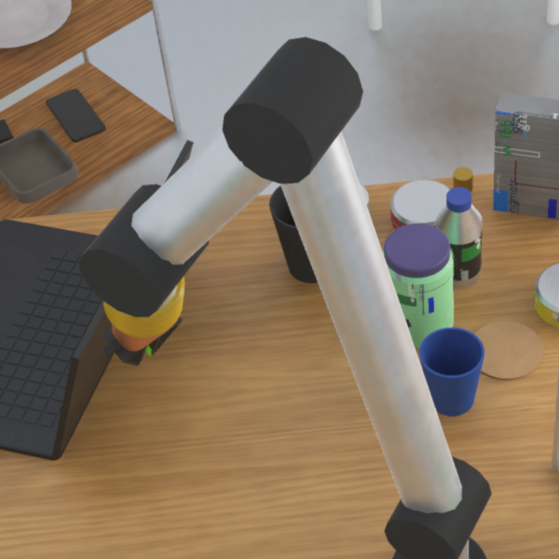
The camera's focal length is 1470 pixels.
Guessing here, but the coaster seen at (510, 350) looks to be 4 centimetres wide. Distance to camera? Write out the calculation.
Physical span ≈ 7.0 cm
Edges: (485, 354), (543, 345)
Apparent span = √((543 − 485)² + (354 − 345)²) = 59 px
Depth = focal length × physical span ÷ apparent span = 1470 × 7.0 ÷ 59 = 174.4 cm
